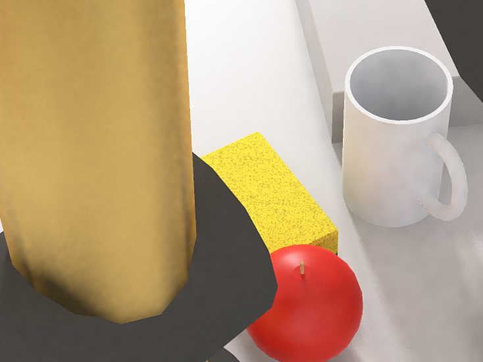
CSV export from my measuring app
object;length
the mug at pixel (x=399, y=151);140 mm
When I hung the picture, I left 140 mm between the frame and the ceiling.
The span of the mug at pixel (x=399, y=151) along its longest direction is 140 mm.
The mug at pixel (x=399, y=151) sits 893 mm from the camera.
